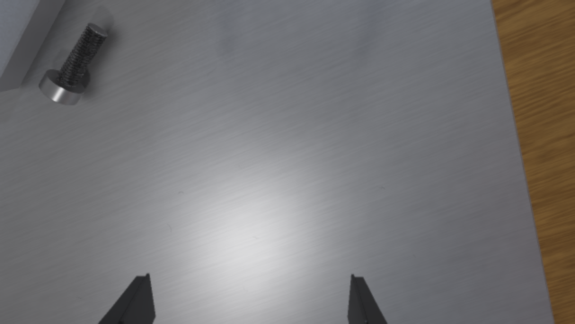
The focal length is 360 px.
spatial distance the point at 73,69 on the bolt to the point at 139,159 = 5.9 cm
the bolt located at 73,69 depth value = 18 cm
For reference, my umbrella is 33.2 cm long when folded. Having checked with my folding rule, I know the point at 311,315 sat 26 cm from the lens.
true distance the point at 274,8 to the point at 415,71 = 8.6 cm
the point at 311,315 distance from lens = 26 cm
